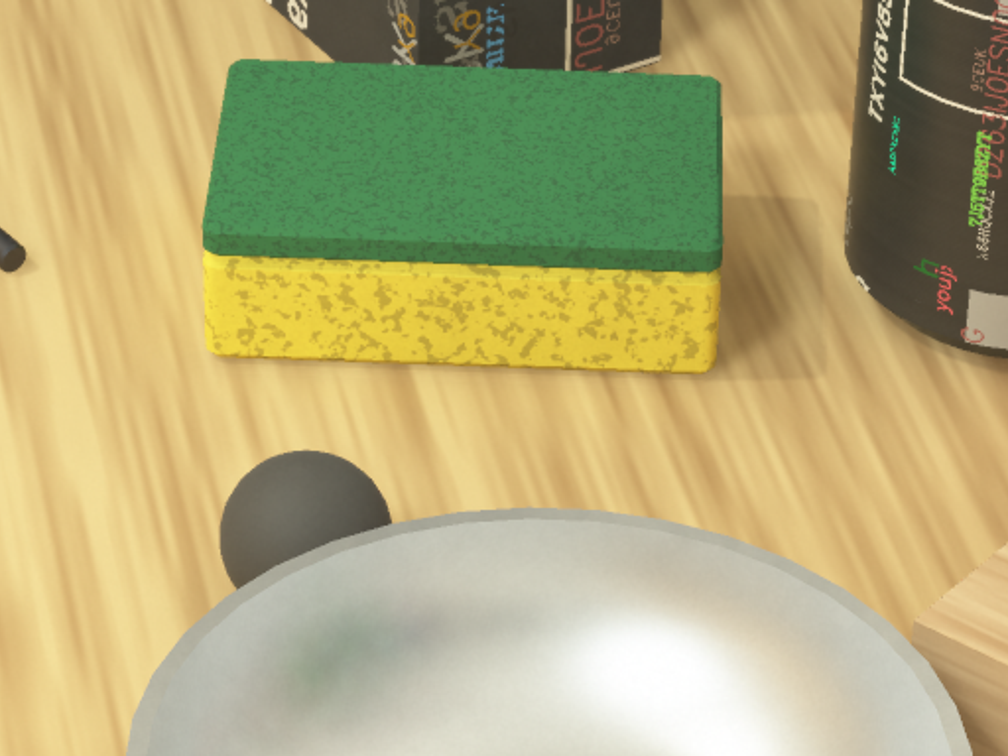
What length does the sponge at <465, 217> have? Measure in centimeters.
8.9 cm
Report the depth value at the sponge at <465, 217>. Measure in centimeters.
74.5 cm
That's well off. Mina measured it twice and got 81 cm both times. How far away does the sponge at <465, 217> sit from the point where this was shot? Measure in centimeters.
81 cm
